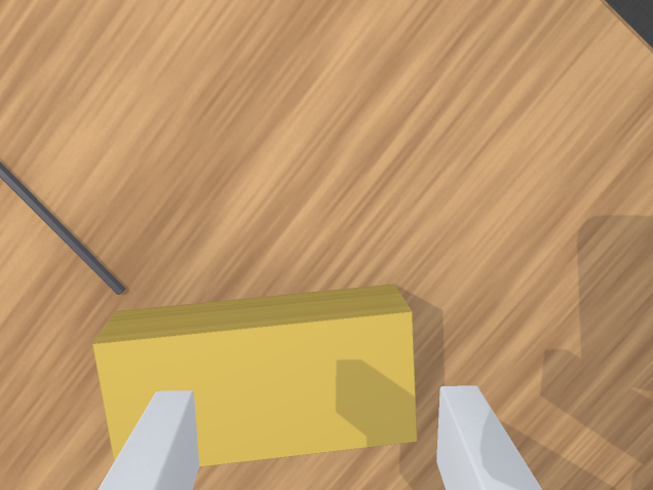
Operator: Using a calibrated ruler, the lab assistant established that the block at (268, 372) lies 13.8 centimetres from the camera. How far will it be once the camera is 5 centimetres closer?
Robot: 8.8 centimetres
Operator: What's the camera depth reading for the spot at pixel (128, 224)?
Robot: 14.8 centimetres
